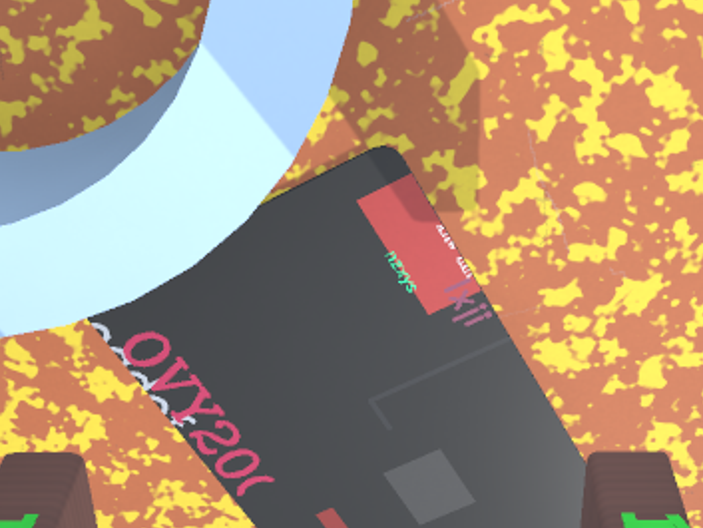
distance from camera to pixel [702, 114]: 14.4 cm
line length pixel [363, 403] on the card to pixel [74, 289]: 5.4 cm
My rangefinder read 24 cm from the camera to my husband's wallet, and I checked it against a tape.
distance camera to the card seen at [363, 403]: 16.9 cm
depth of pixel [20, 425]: 17.4 cm
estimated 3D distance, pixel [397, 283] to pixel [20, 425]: 6.6 cm
